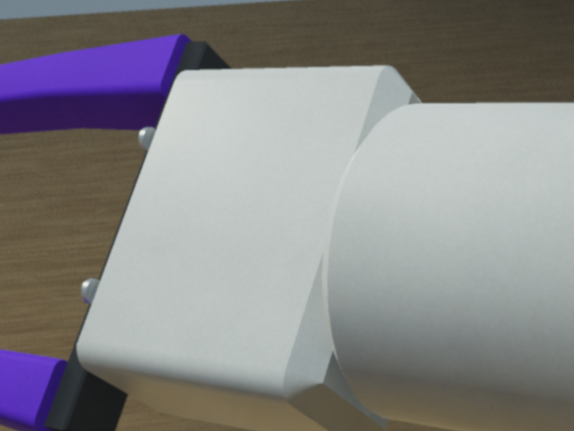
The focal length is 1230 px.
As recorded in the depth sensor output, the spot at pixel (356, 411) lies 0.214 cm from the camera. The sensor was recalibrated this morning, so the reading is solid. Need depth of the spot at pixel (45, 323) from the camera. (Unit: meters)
2.329 m.

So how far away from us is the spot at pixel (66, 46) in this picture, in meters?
4.149 m.

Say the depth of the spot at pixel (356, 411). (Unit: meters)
That 0.214 cm doesn't fit this picture. I'd estimate 0.214 m.

